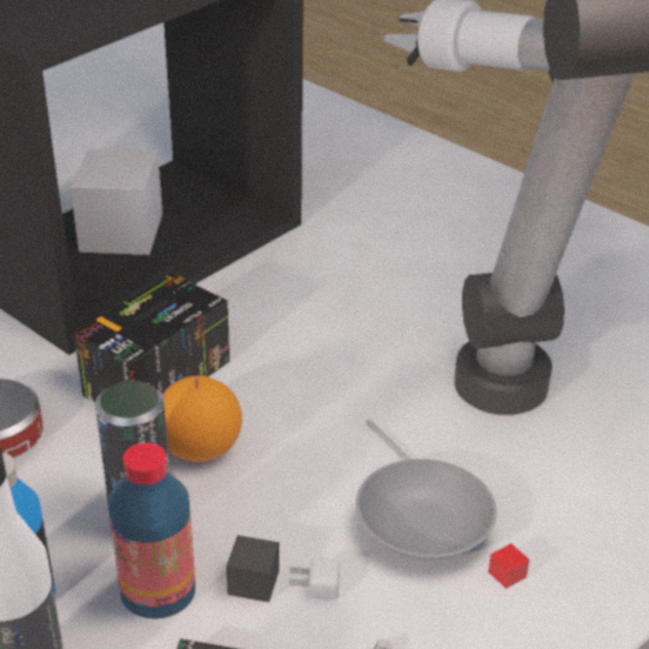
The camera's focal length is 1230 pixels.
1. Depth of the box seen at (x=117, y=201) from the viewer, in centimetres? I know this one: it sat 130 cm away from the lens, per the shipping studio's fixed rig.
130 centimeters.
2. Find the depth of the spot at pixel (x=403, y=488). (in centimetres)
105.4 centimeters.
